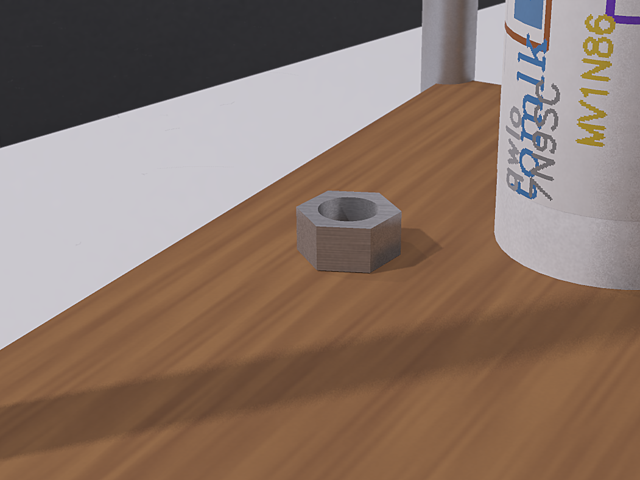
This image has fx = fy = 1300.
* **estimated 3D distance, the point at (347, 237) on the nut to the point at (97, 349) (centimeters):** 5.7
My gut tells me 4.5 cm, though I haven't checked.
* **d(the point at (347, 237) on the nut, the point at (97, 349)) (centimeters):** 5.7
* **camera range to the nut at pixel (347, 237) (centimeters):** 26.4
